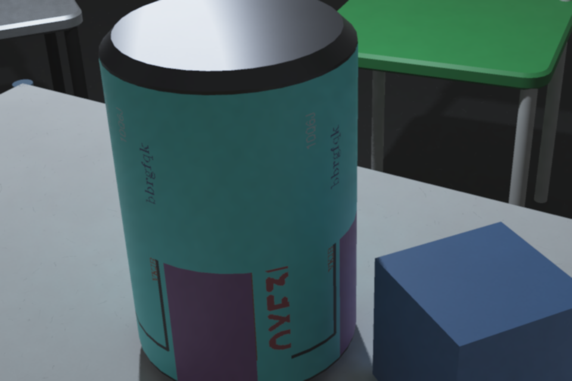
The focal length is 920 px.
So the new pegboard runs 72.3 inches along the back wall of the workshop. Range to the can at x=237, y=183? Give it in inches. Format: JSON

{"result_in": 9.6}

